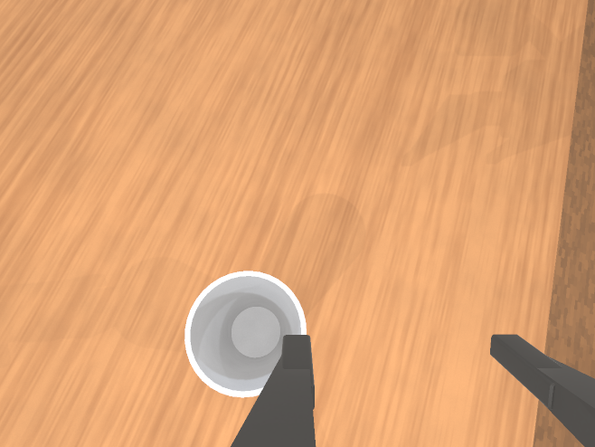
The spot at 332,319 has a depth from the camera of 30.3 centimetres.
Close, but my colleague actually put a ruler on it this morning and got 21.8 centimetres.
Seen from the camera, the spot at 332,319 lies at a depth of 21.8 centimetres.
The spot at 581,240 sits 86.8 centimetres from the camera.
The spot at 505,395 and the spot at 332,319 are 11.3 centimetres apart.
